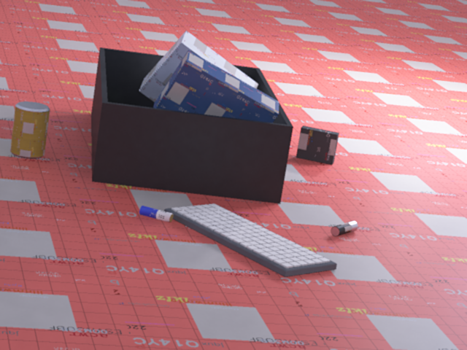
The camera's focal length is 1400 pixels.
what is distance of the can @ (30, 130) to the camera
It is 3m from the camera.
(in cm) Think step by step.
Distance = 300.0 cm, as given
No estimate is needed, so the answer is 300.0 cm.
